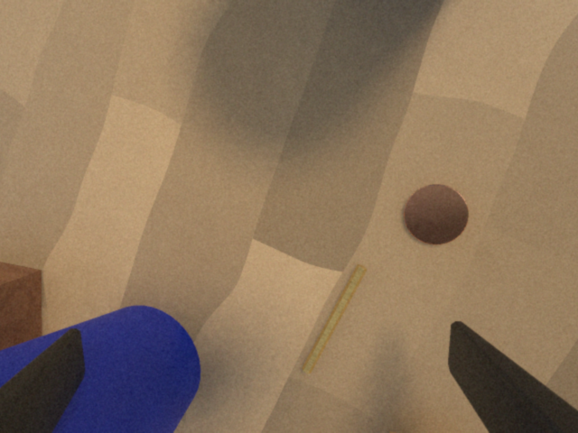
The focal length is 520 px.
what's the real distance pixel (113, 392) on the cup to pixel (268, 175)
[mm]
92

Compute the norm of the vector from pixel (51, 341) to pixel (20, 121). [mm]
108

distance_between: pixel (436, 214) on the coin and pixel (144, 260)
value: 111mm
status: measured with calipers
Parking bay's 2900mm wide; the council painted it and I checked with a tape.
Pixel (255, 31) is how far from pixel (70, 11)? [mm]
76

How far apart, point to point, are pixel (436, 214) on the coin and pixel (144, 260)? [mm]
111

